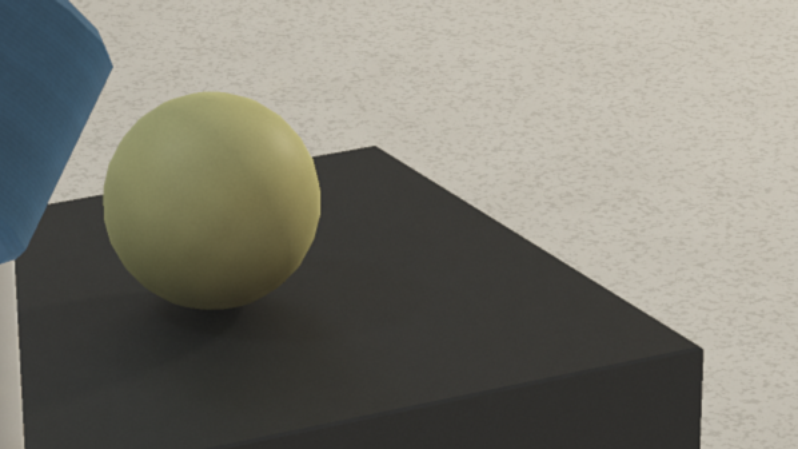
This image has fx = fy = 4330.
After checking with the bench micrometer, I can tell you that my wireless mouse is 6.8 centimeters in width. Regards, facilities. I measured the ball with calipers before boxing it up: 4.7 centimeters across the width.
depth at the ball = 93.5 centimeters
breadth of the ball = 4.7 centimeters
